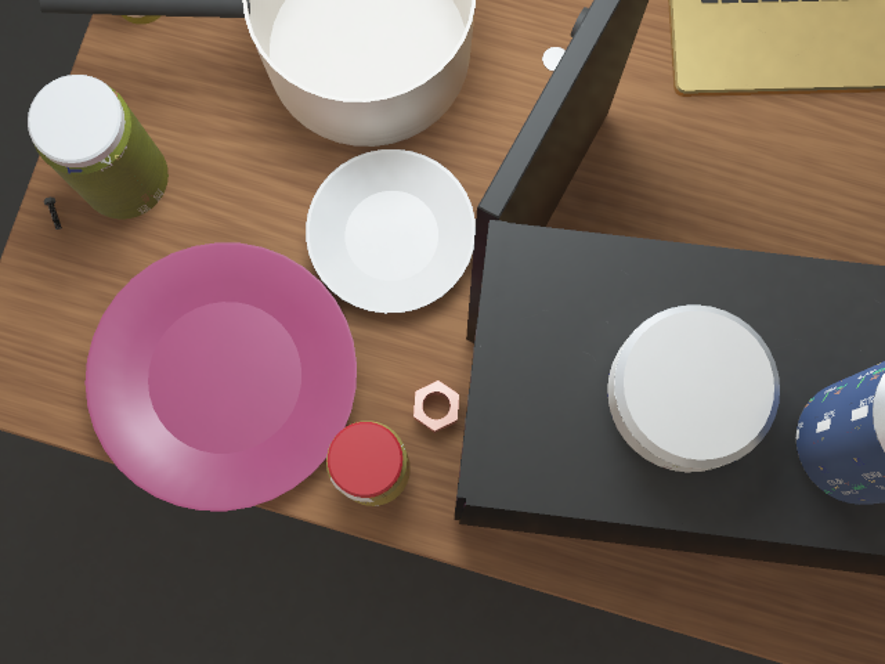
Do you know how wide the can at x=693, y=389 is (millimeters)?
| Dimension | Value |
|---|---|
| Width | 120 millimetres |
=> 120 millimetres
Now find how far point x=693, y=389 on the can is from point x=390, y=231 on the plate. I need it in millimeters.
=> 714 millimetres
